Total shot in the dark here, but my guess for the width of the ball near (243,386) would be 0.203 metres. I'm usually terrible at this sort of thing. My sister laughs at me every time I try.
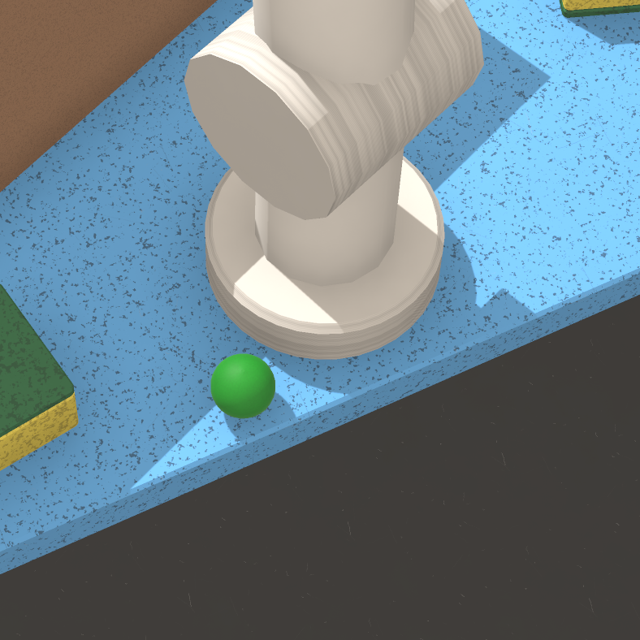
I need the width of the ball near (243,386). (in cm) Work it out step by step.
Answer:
Depth ~ 112.9 cm
Endpoints: (210, 385), (274, 385)
Size in the image = 274 - 210 = 64 px
Focal length ~ 2250 px
Actual size = depth * size in the image / focal length = 112.9 * 64 / 2250 = 3.2 cm
